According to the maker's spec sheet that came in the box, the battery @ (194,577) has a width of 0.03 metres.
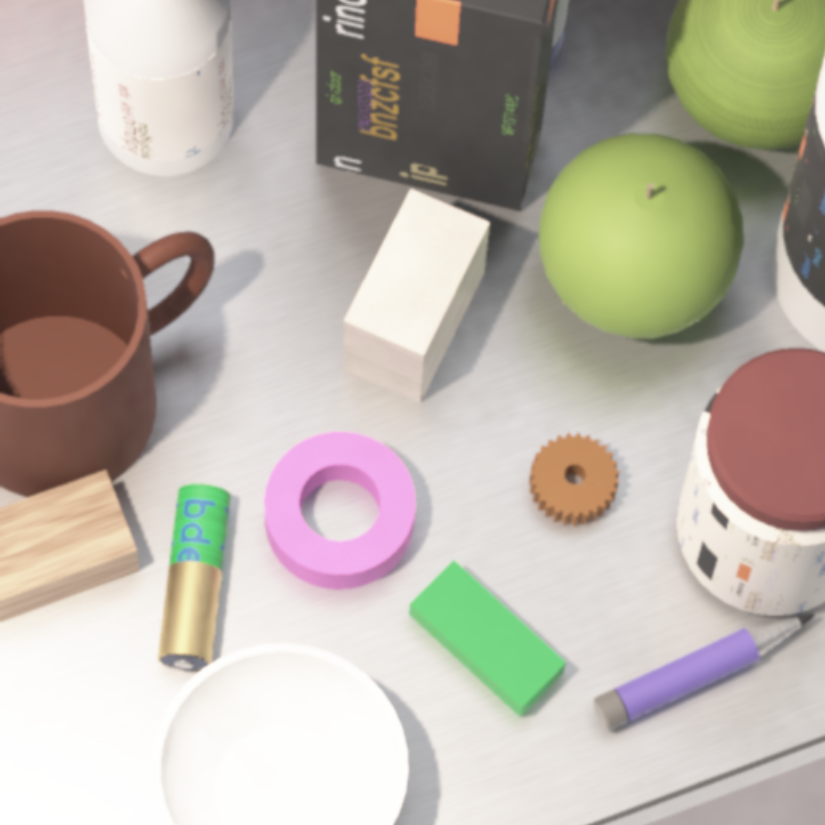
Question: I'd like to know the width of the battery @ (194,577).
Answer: 0.03 metres.

